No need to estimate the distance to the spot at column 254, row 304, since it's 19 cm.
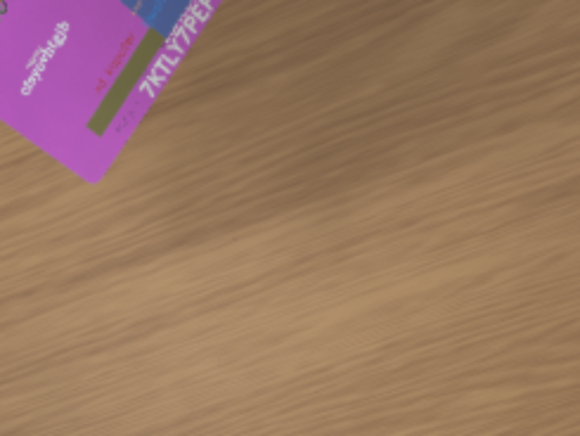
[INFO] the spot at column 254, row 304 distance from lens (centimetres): 19
